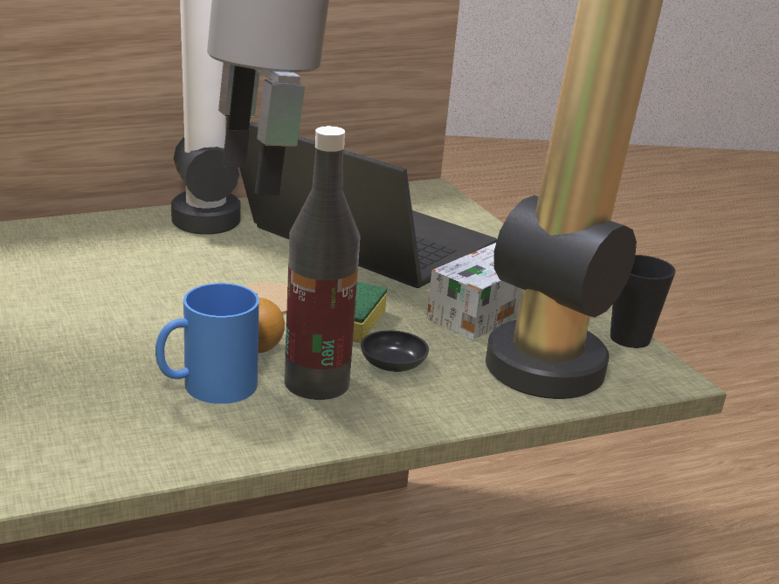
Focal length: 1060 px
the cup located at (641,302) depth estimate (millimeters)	1276
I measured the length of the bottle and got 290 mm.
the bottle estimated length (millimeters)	290
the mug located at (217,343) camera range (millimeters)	1082
